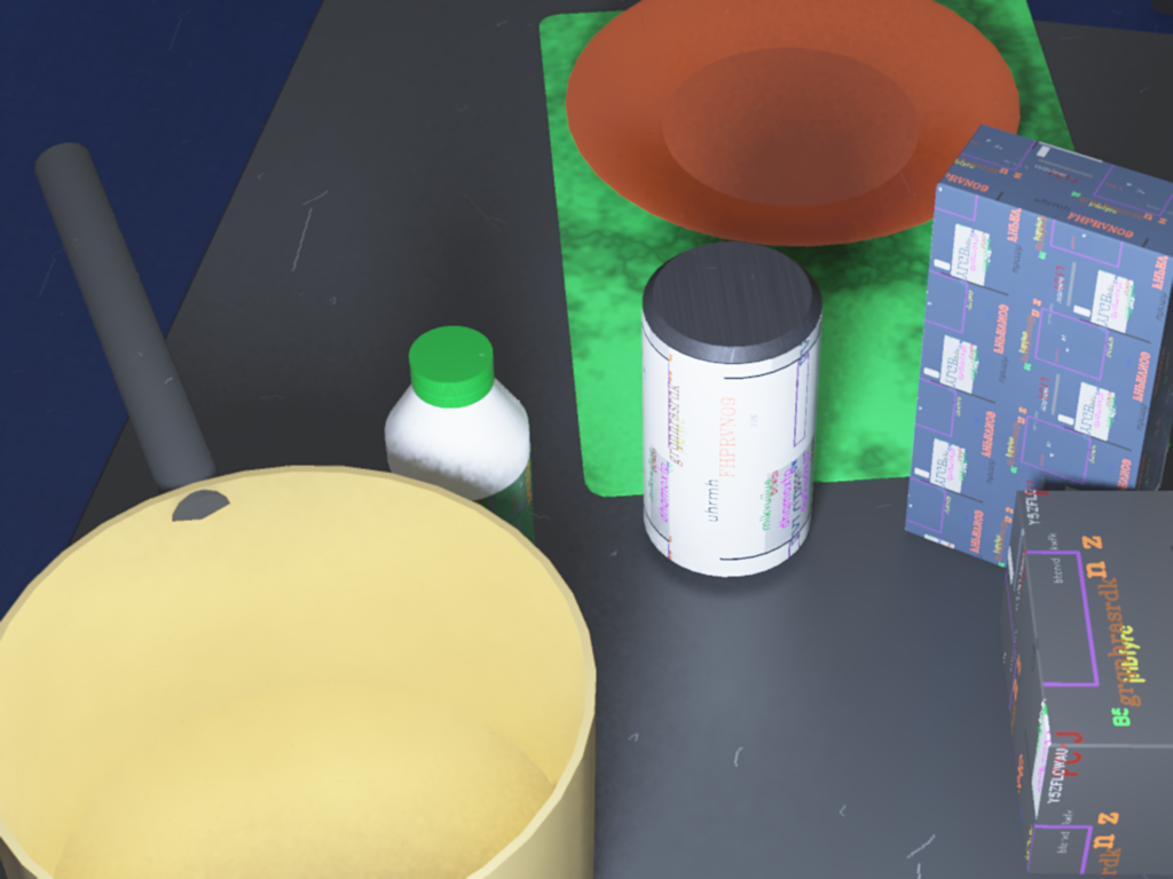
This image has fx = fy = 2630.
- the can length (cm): 13.3
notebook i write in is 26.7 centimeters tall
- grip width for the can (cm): 6.4
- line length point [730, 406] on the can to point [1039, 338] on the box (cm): 11.3
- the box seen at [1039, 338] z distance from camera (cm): 93.6
